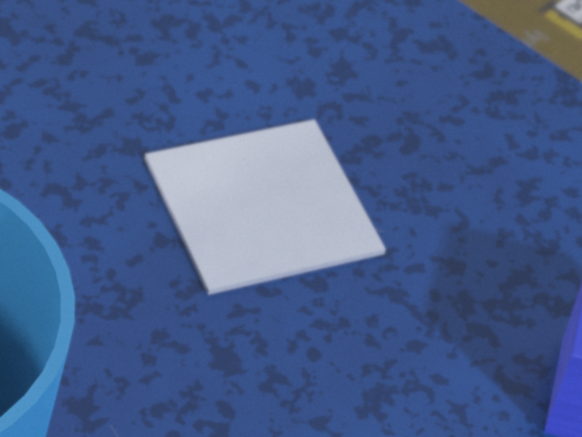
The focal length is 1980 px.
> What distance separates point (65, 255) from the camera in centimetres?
57.7 cm
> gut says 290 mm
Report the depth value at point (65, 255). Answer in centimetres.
57.7 cm
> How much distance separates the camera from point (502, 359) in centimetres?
56.9 cm
